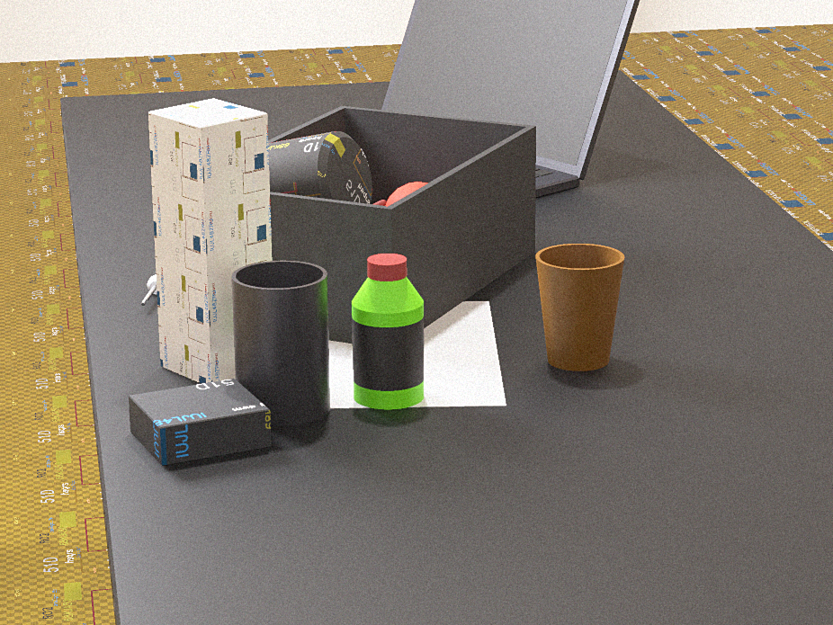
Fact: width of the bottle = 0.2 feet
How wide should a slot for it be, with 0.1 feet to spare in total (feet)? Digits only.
0.3
